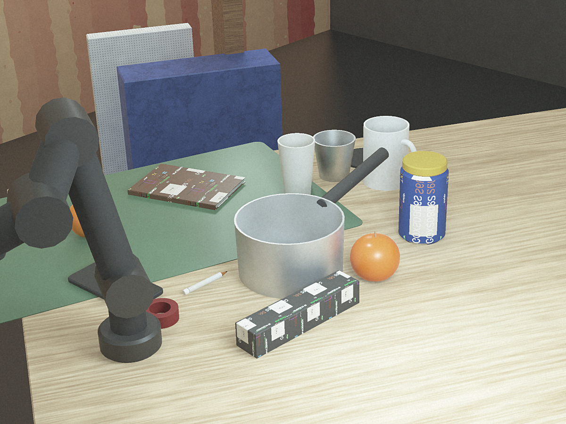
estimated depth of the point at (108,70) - 3.46 metres
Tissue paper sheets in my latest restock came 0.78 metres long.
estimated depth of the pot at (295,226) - 1.61 metres
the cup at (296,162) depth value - 1.73 metres
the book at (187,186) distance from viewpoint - 1.82 metres
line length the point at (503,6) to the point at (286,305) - 3.96 metres
